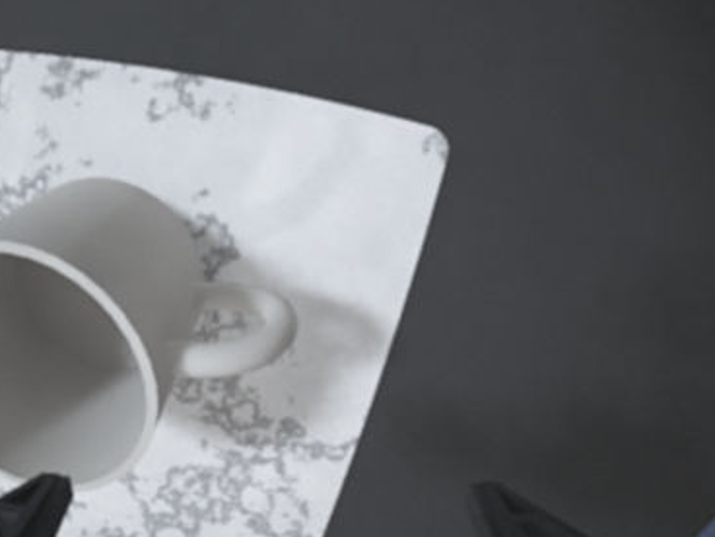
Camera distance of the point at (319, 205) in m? Approx. 0.204 m.
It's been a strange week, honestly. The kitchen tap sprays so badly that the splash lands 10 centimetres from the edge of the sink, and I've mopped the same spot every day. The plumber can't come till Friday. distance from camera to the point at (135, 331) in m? Approx. 0.131 m.
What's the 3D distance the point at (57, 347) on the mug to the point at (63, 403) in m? Approx. 0.034 m.
